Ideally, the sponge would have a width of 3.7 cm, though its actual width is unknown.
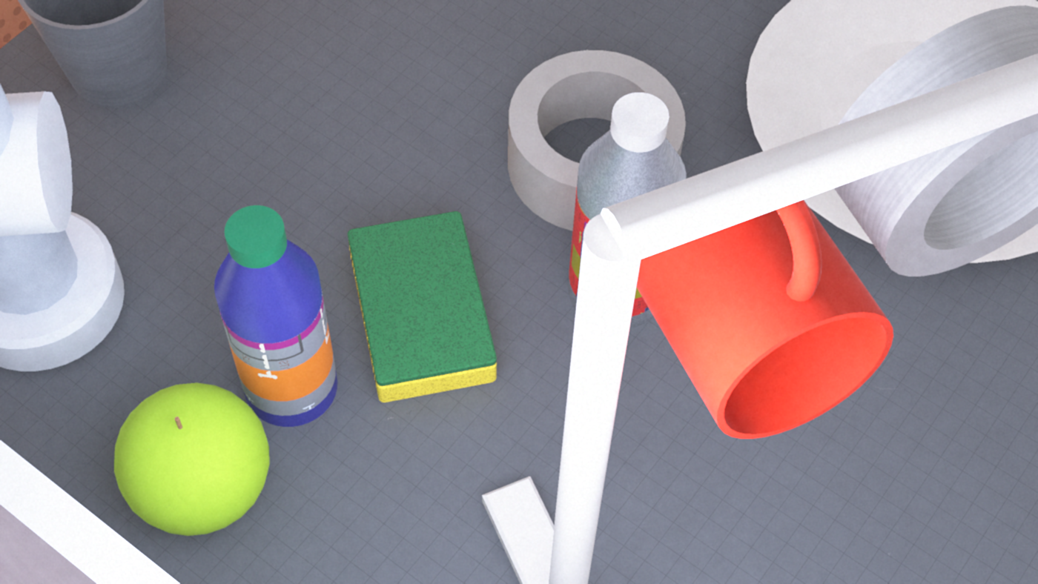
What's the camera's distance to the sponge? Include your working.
True span ~ 7.2 cm
Endpoints: (362, 317), (481, 293)
Span in pixels = sqrt((481 - 362)**2 + (317 - 293)**2) = 121 px
Focal length ~ 1490 px
Distance from the camera = focal length * true span / span in pixels = 1490 * 7.2 / 121 = 88.7 cm
